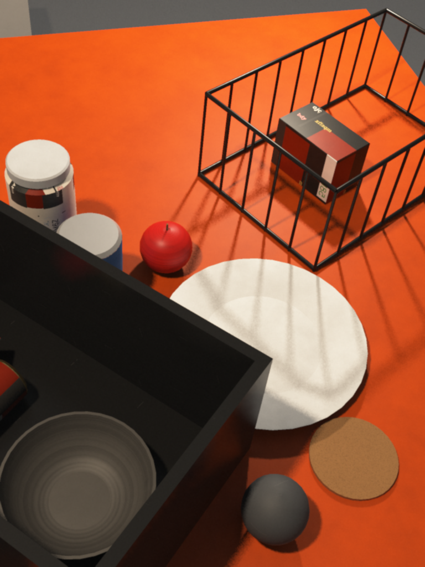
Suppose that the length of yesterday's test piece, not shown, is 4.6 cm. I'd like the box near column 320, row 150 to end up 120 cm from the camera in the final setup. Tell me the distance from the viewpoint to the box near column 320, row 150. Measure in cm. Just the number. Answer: 101.8
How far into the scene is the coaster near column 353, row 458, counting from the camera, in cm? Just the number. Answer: 80.5
